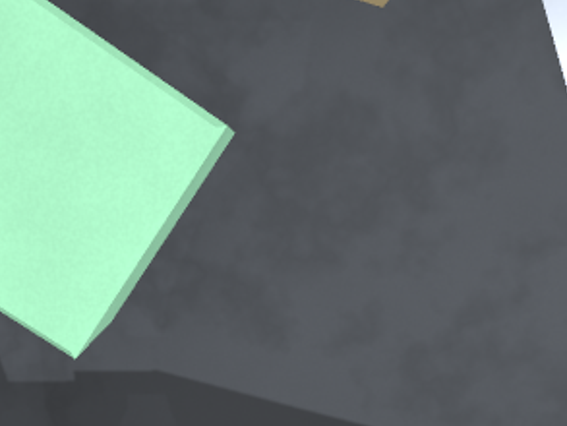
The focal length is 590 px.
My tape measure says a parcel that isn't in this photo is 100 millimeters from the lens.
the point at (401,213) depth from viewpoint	138 millimeters
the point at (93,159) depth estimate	105 millimeters
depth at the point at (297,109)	136 millimeters
